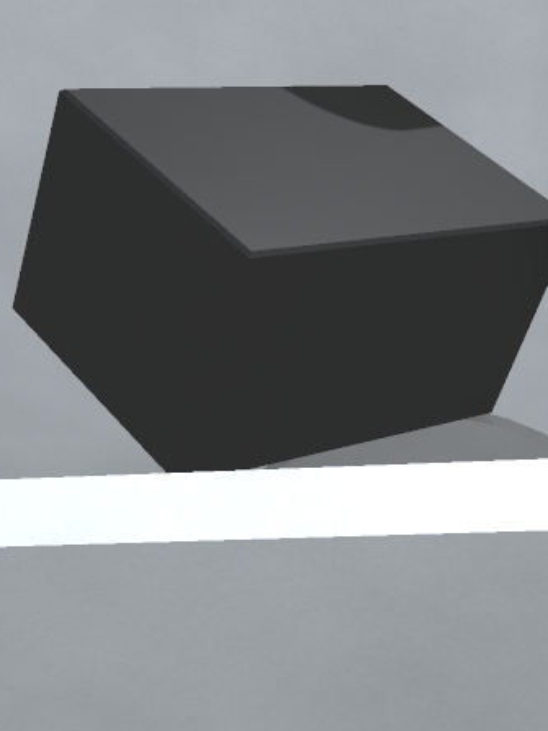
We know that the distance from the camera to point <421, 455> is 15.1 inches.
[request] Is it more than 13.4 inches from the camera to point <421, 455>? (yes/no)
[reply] Yes
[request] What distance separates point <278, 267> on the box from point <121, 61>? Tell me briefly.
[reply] 6.1 inches
